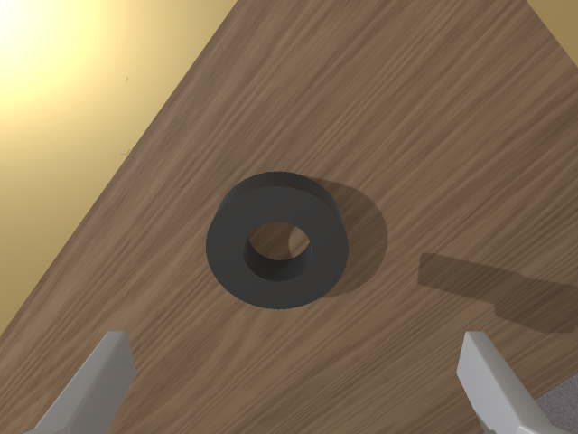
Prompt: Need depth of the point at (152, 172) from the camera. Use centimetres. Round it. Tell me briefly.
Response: Maybe 19 centimetres.

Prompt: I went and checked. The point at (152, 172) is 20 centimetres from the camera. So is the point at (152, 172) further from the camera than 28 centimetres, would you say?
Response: nope

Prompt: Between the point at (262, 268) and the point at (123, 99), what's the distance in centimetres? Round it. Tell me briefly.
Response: I get 11 centimetres.

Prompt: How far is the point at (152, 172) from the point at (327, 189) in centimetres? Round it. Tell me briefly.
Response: I get 9 centimetres.

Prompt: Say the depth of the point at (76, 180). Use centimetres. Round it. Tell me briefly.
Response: That's 20 centimetres.

